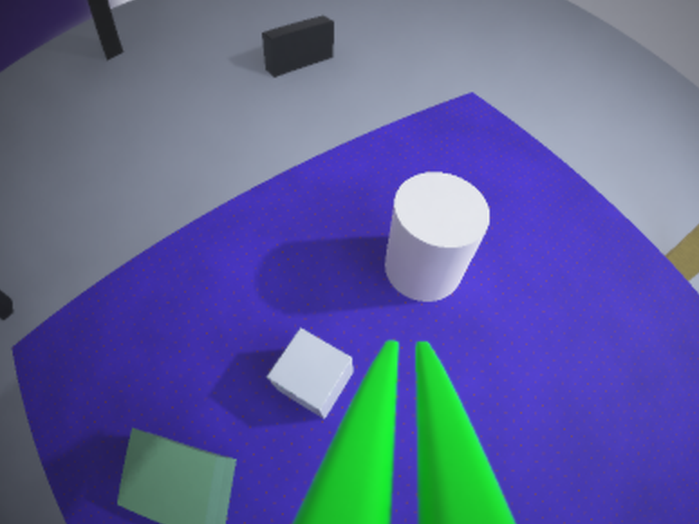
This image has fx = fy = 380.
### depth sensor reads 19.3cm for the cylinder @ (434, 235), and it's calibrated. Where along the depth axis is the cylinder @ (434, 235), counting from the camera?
19.3cm.

